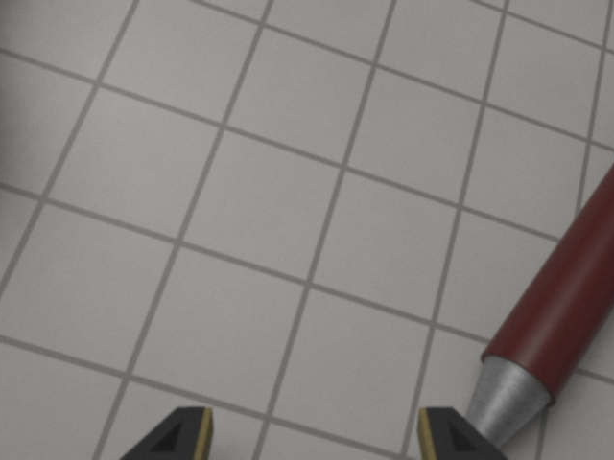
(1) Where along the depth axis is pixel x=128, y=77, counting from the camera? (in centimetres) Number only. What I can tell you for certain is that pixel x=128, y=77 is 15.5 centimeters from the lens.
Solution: 15.5
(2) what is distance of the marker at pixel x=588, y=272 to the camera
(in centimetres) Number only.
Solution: 13.8
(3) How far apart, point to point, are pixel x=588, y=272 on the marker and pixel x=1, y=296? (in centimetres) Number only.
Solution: 12.3
